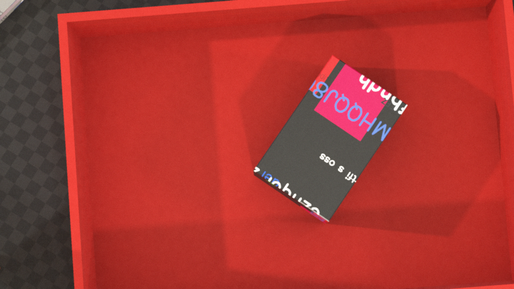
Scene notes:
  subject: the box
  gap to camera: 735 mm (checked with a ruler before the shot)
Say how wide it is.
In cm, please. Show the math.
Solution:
Depth = 73.5 cm (as stated)
Opposite edges: (292, 114), (366, 164)
Apparent size = √((366 − 292)² + (164 − 114)²) = 89 px
Focal length ≈ 1130 px
True size = depth × apparent size / focal length = 73.5 × 89 / 1130 = 5.8 cm
